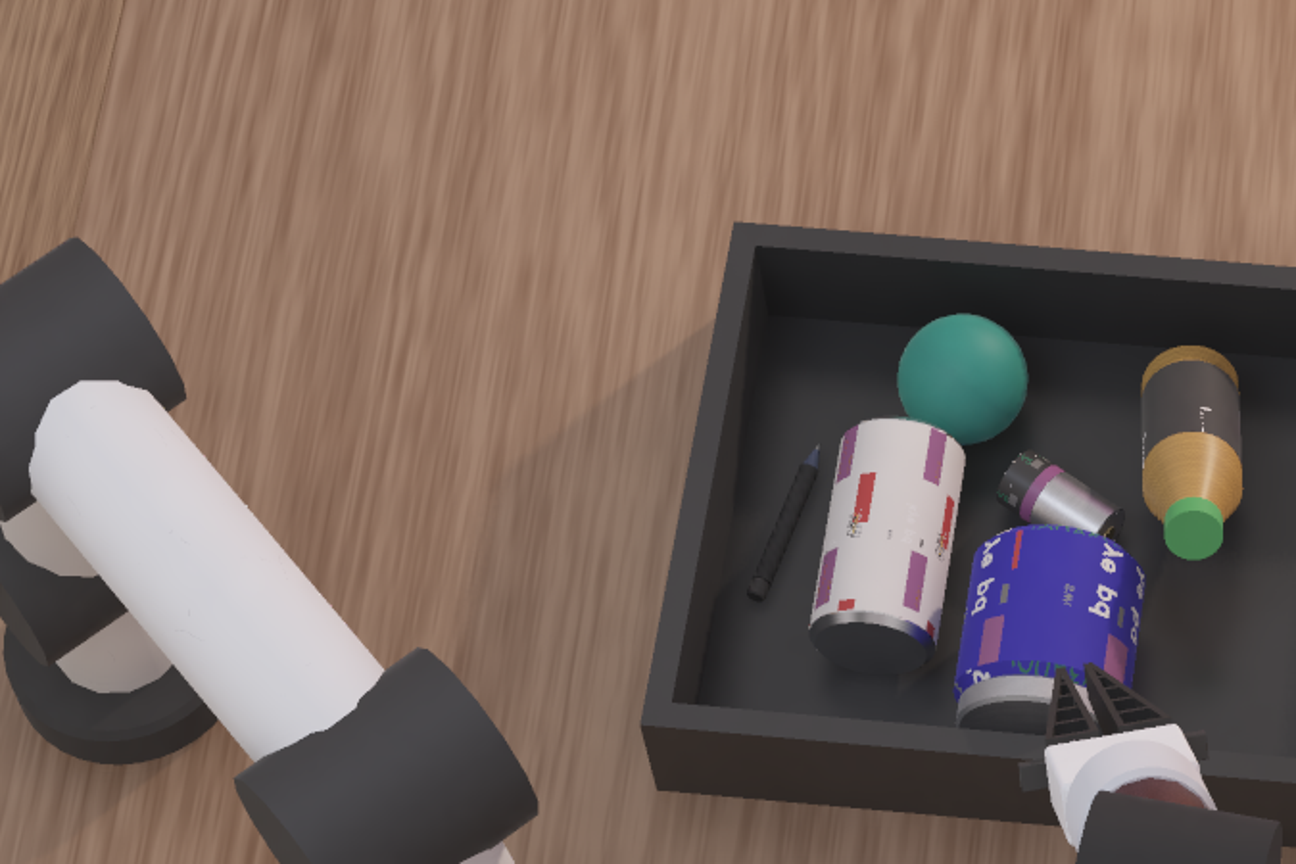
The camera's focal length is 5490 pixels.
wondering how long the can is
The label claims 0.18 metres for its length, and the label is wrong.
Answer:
It comes to about 0.13 metres.
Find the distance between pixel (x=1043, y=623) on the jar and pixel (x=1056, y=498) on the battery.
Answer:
~0.12 metres
